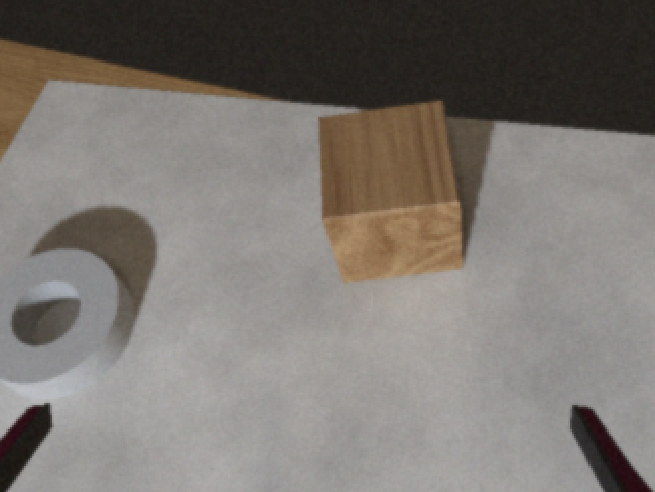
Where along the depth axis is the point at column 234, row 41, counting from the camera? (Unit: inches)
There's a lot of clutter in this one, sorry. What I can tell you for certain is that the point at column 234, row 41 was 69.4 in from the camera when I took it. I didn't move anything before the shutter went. 69.4 in
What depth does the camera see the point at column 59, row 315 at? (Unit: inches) 15.5 in
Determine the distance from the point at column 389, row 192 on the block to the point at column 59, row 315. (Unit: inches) 7.3 in
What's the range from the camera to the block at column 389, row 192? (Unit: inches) 12.9 in
